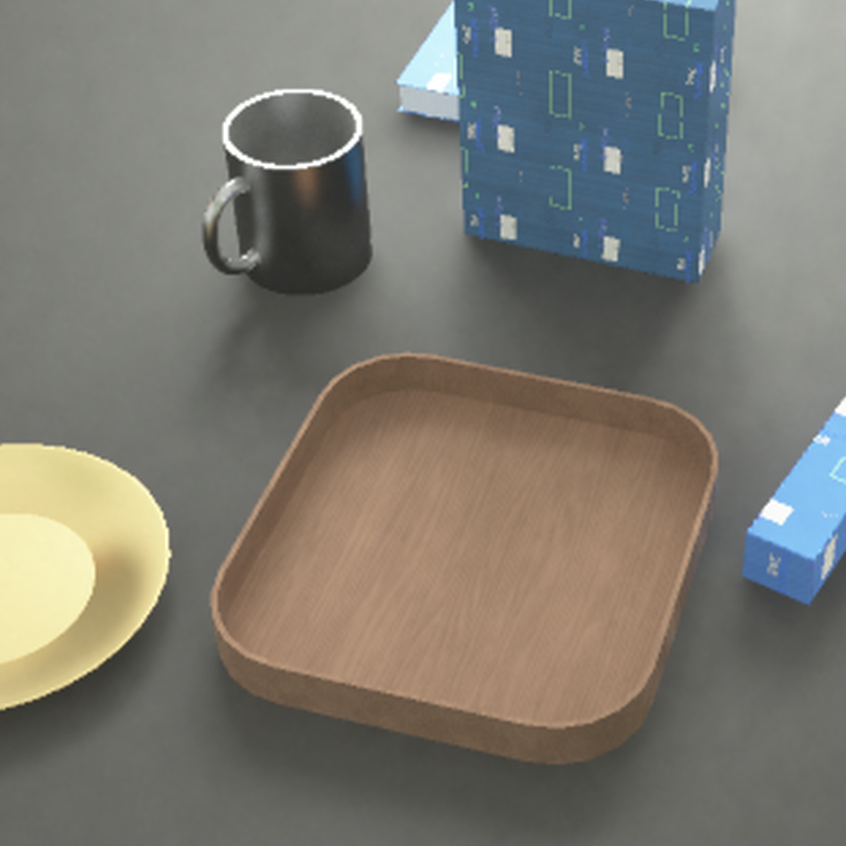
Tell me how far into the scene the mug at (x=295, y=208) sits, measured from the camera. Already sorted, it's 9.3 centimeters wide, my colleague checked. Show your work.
Actual size = 9.3 cm (your figure)
Edge pixels: (216, 193), (365, 193)
Size in pixels = 365 - 216 = 149 px
Focal length ≈ 1890 px
Depth = focal length · actual size / size in pixels = 1890 · 9.3 / 149 = 118.0 cm
